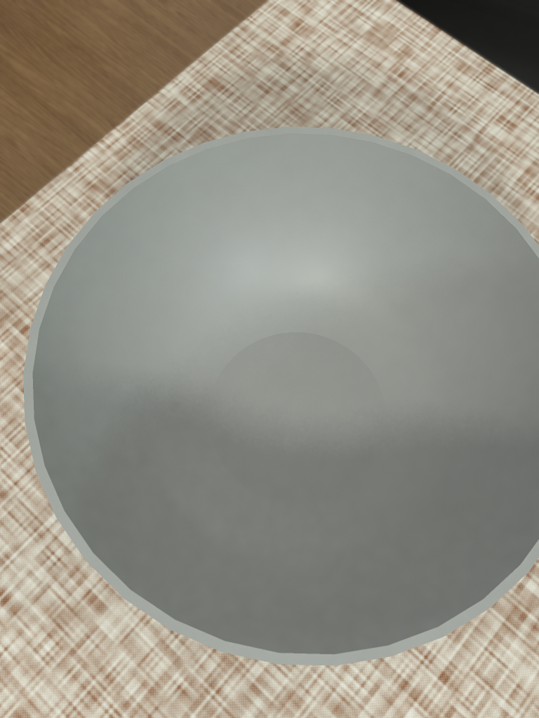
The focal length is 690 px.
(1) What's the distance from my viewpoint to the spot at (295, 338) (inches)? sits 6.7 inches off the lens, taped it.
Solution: The depth is 6.7 inches.
